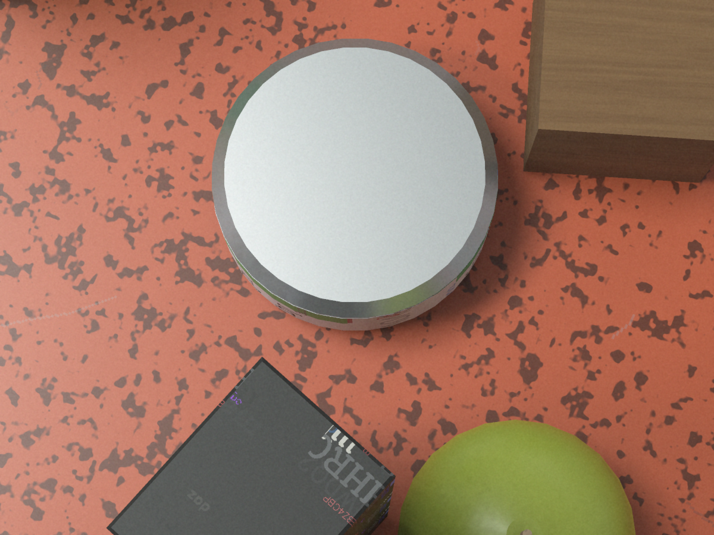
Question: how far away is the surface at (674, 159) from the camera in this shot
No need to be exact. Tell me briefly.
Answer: 58 cm, roughly.

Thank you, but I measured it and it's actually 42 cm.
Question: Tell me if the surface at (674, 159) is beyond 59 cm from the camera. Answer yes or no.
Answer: No

